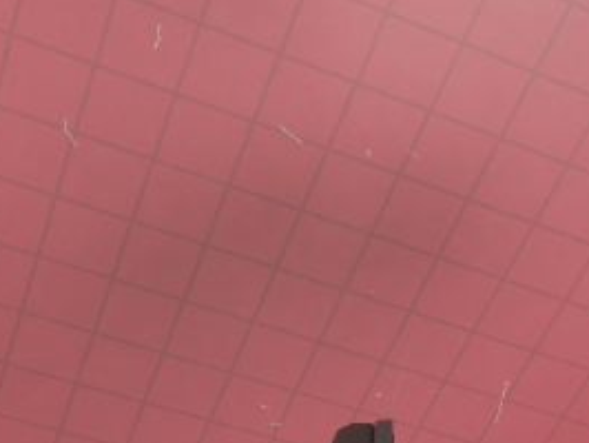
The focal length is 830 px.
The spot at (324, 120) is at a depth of 21.1 cm.
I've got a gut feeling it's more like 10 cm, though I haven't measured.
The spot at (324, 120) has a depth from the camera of 21.1 cm.
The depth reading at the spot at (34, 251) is 24.1 cm.
